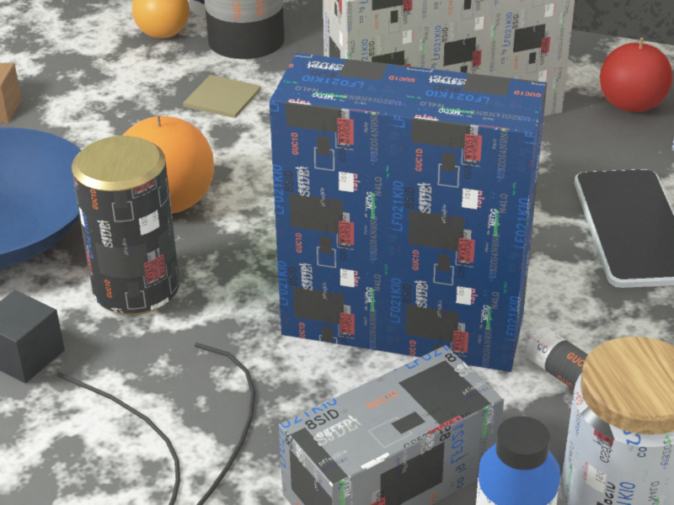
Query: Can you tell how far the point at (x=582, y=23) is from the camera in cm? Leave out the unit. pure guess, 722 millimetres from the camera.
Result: 151.6
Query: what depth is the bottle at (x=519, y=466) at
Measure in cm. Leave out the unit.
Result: 74
